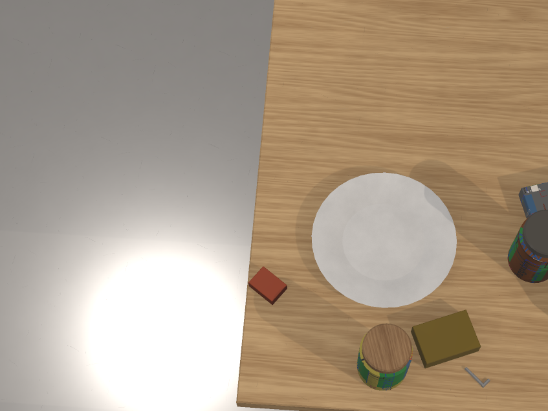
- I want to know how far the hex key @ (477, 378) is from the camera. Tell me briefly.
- Maybe 1.43 metres.
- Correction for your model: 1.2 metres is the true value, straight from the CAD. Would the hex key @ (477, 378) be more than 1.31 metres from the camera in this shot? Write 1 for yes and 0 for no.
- 0
